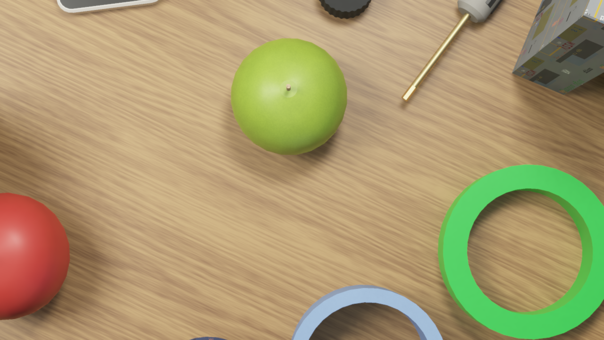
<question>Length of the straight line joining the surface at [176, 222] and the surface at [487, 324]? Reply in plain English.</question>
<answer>approx 0.201 metres</answer>
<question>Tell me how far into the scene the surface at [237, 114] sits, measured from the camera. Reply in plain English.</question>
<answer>The depth is 0.611 metres.</answer>
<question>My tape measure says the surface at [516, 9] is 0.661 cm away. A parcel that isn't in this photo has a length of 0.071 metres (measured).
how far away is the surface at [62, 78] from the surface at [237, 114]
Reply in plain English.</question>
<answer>Approximately 0.125 metres.</answer>
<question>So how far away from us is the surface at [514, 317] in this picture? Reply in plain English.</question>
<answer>0.624 metres.</answer>
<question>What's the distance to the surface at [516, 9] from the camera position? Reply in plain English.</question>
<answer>That 0.661 cm doesn't fit this picture. I'd estimate 0.661 metres.</answer>
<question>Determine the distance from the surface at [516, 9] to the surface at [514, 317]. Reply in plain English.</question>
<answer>About 0.194 metres, straight-line.</answer>
